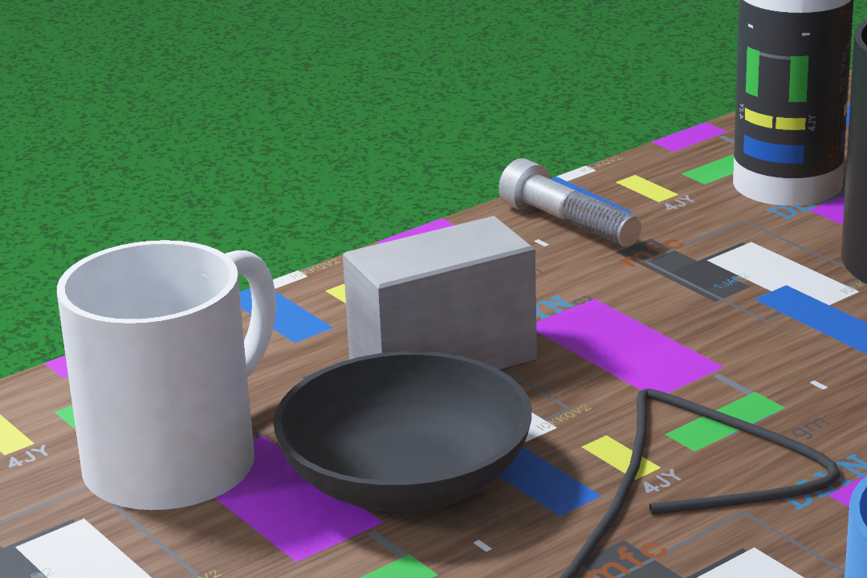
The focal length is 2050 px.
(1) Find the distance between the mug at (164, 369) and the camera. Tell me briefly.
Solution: Somewhere near 77 cm.
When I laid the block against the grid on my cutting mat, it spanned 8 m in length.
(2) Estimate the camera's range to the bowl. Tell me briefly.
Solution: Roughly 83 cm from the viewpoint.
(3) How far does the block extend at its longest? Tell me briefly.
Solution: I think there's been a mix-up: it looks like 8 cm, not 8 m.
